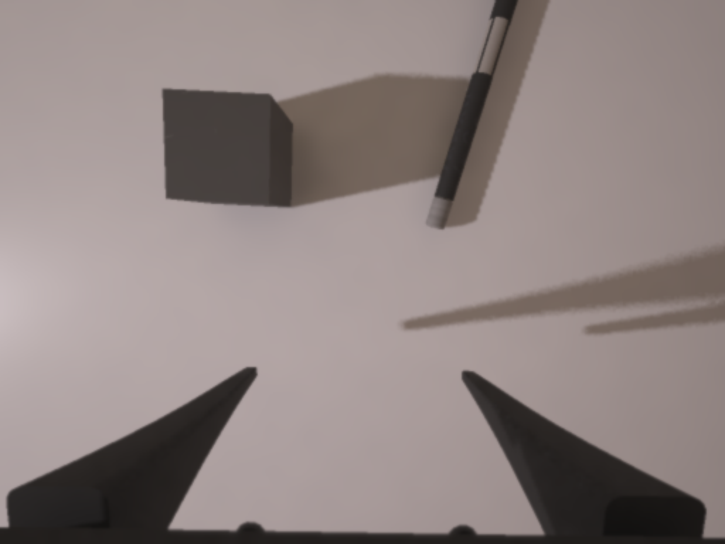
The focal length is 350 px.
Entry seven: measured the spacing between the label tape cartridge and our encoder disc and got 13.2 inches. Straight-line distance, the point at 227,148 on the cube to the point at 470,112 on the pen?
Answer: Approximately 4.1 inches
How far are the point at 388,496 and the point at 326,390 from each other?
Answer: Approximately 2.8 inches
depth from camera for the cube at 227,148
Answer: Approximately 5 inches
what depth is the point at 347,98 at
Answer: Approximately 6.3 inches
